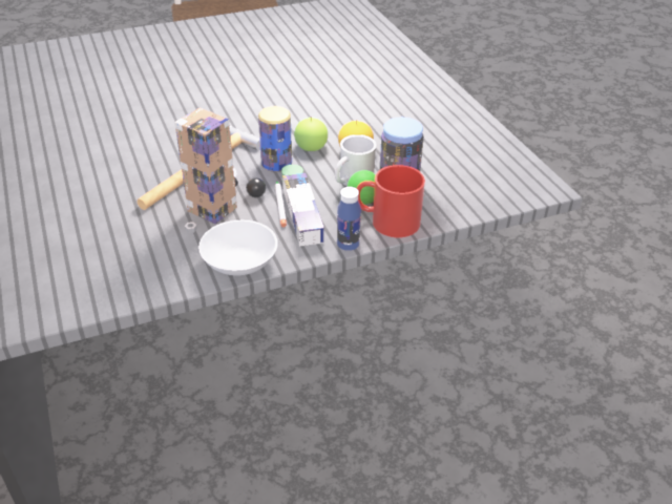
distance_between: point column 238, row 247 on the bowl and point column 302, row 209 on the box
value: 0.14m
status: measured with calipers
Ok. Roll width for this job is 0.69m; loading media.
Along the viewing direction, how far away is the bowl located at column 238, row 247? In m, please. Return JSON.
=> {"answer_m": 1.36}
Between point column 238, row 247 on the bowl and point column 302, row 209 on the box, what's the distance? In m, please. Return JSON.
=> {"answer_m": 0.14}
